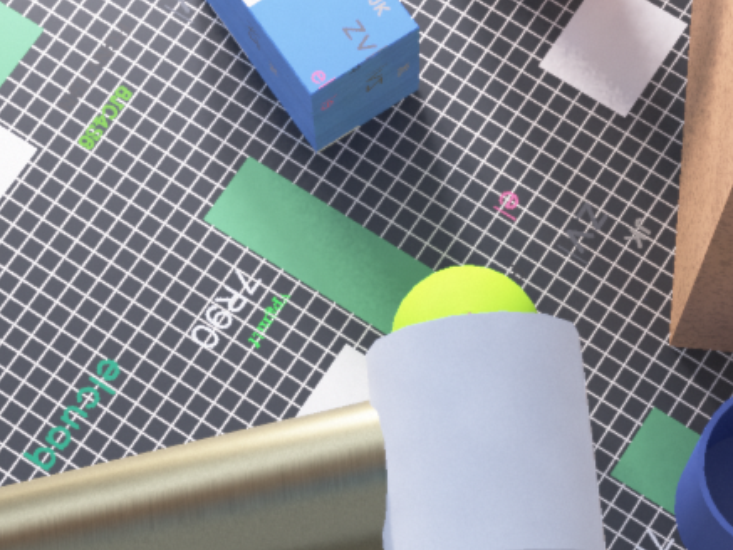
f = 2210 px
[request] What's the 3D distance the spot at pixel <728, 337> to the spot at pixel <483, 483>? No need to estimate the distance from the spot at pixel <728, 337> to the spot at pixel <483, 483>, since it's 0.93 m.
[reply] 0.93 m
